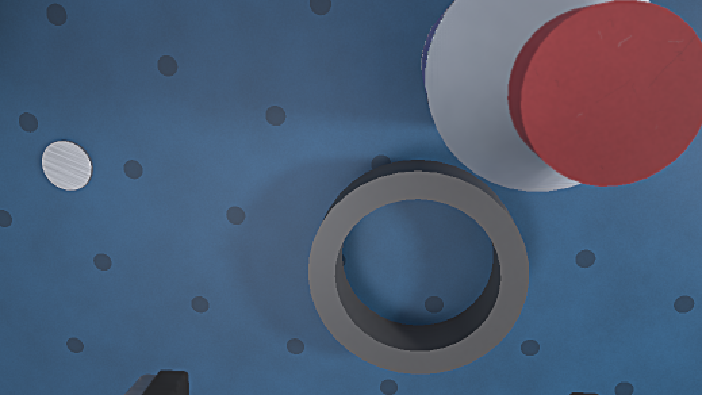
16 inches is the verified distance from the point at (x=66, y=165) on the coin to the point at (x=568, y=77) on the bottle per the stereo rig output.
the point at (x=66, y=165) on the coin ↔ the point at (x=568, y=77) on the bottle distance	16 inches
